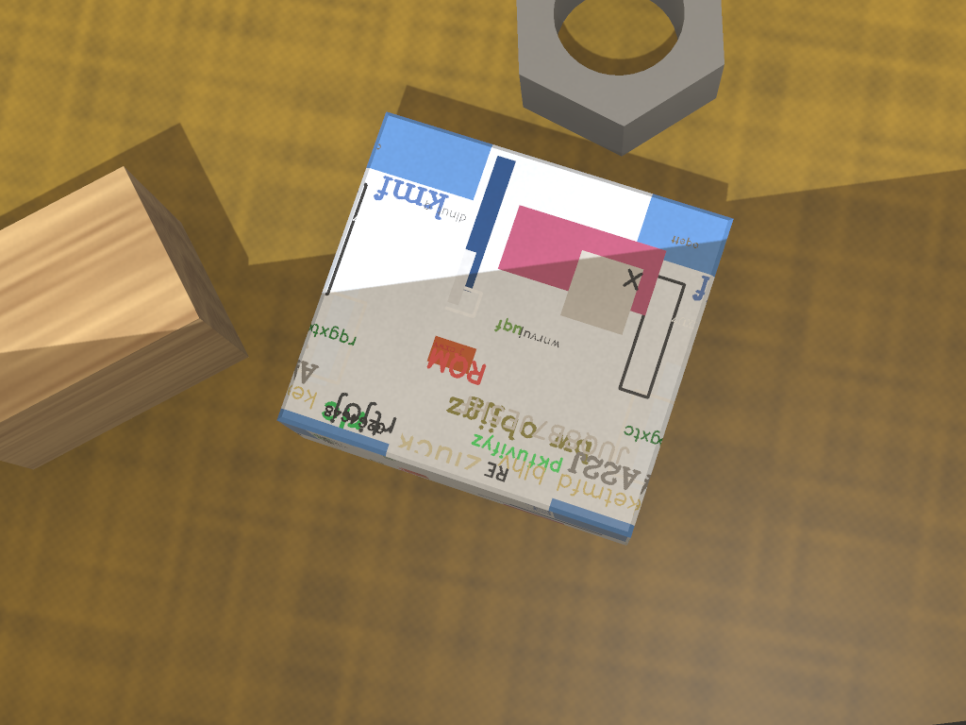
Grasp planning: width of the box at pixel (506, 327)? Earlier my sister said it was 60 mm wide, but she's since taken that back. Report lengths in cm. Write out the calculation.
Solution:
Distance from the camera ≈ 29.1 cm
Opposite edges: (332, 266), (680, 382)
Size in pixels = √((680 − 332)² + (382 − 266)²) = 367 px
Focal length ≈ 1640 px
Physical size = distance from the camera × size in pixels ÷ focal length = 29.1 × 367 ÷ 1640 = 6.5 cm
